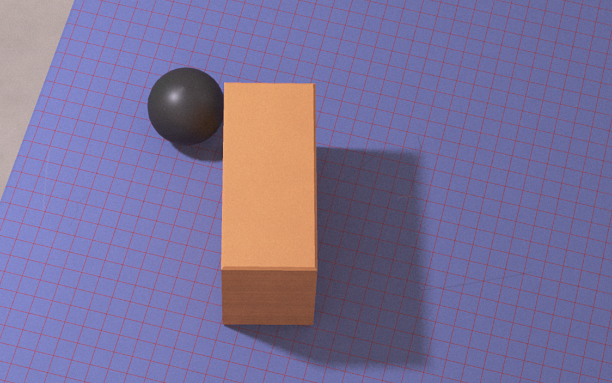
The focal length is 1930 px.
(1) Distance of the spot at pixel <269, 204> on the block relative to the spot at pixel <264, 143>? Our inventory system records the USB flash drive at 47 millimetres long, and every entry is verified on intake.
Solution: 37 millimetres.
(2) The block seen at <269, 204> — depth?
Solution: 1006 millimetres.
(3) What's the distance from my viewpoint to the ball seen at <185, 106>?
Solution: 1067 millimetres.
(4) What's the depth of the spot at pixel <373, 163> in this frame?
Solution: 1100 millimetres.
